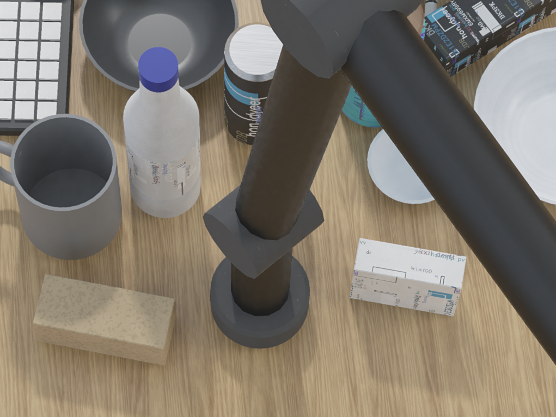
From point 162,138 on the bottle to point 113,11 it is 0.8 ft.
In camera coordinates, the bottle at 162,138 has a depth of 5.7 ft.
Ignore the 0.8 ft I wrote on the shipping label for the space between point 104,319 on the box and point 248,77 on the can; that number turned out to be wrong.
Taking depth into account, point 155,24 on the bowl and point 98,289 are 0.9 ft apart.
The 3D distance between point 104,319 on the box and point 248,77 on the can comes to 0.7 ft.
